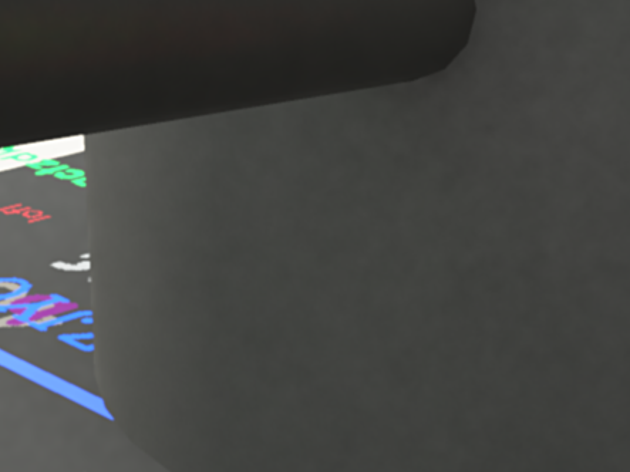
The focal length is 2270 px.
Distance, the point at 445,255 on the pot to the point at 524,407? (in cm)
Around 2.5 cm
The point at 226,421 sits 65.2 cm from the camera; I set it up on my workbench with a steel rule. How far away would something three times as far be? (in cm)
195.6 cm
